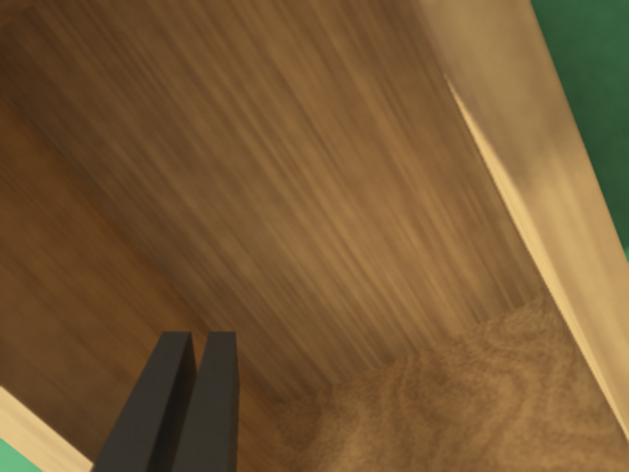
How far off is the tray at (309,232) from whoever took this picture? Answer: About 4.5 inches.
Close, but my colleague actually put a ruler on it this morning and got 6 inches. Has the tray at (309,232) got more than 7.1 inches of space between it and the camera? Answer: no
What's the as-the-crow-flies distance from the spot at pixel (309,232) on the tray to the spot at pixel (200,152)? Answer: Straight line: 1.4 inches.
